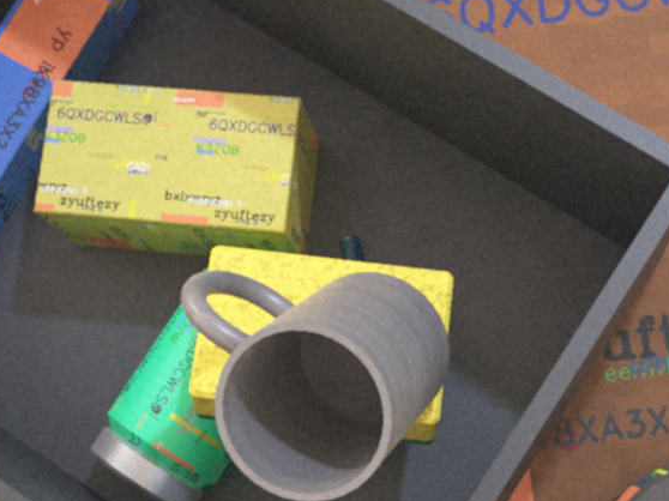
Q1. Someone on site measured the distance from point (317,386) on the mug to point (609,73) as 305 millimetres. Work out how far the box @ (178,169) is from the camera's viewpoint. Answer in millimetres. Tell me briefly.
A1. The depth of the box @ (178,169) is 877 millimetres.

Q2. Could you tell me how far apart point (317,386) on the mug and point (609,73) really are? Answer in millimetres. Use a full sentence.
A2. Taking depth into account, point (317,386) on the mug and point (609,73) are 305 millimetres apart.

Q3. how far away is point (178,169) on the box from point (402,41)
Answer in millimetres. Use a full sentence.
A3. The direct distance between point (178,169) on the box and point (402,41) works out to 155 millimetres.

